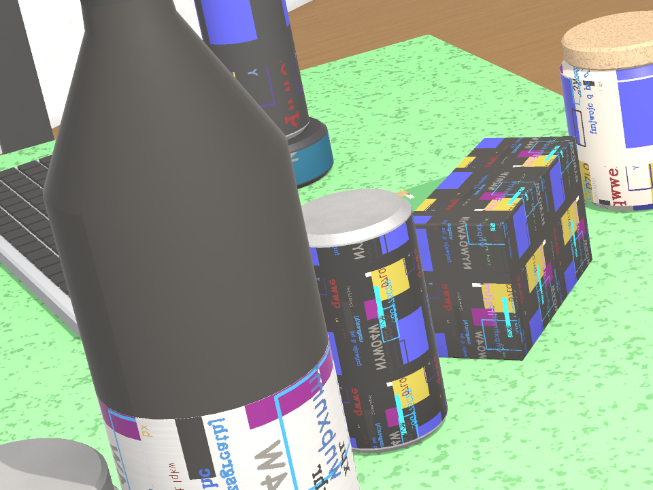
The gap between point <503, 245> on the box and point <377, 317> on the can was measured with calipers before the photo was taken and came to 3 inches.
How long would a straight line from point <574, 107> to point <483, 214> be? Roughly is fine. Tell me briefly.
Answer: Straight line: 6 inches.
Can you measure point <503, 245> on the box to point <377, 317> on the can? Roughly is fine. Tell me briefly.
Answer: The stated value is 3 inches.
